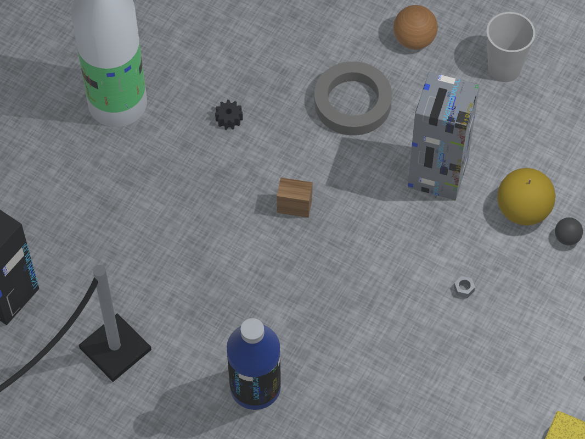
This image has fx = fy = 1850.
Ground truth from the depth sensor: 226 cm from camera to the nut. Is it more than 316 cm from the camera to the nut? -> No.
